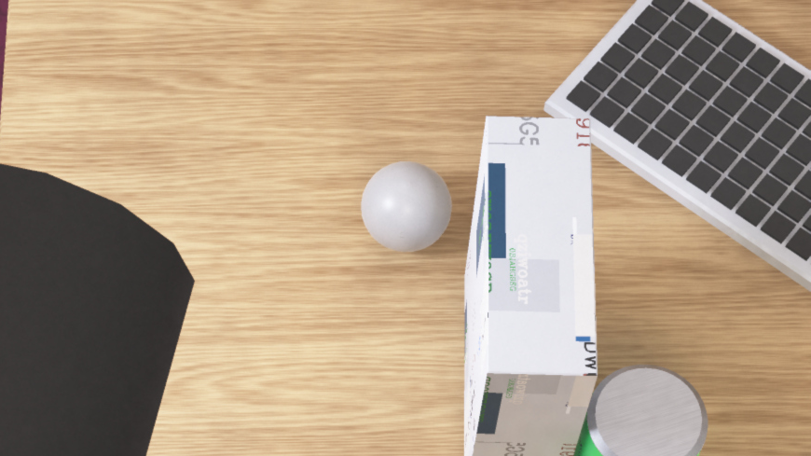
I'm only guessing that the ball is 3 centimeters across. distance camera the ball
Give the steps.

Actual size ≈ 5.6 cm
Endpoints: (361, 206), (451, 206)
Size in the image = 451 - 361 = 90 px
Focal length ≈ 1960 px
Depth = focal length · actual size / size in the image = 1960 · 5.6 / 90 = 122.0 cm
